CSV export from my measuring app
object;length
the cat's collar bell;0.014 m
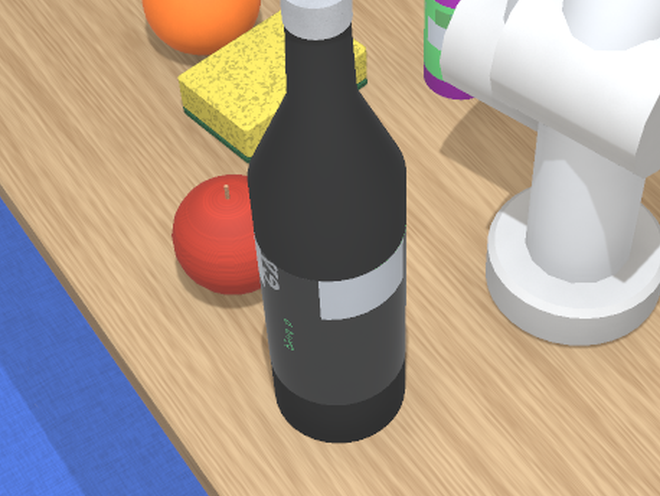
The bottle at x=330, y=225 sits 0.637 m from the camera.
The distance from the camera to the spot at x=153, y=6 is 0.944 m.
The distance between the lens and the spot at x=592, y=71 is 0.676 m.
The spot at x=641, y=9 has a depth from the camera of 0.655 m.
